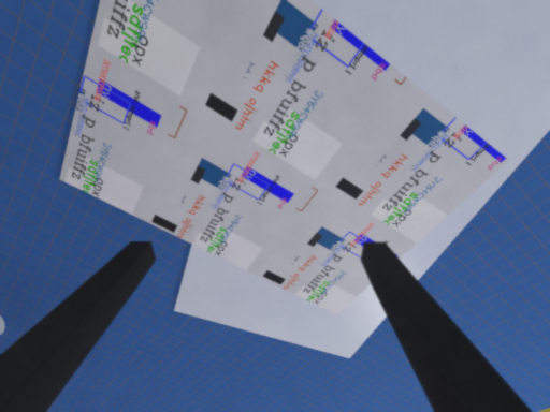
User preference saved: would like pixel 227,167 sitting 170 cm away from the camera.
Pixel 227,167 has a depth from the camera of 20.6 cm.
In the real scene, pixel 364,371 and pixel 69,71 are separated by 43.9 cm, point to point.
